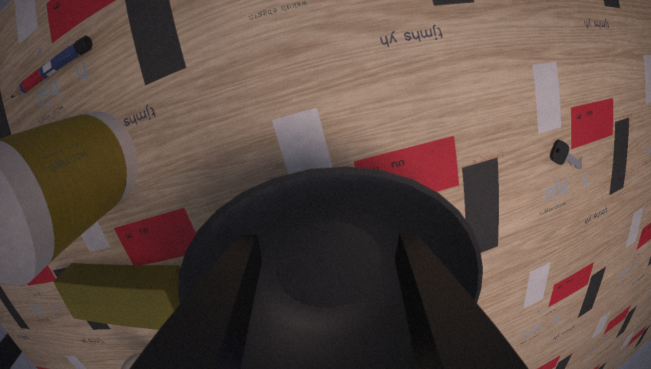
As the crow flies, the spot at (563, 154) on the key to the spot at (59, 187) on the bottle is 32.4 cm.
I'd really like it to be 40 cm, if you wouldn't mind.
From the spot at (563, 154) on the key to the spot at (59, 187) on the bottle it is 32.4 cm.
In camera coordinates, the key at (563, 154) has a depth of 18.9 cm.
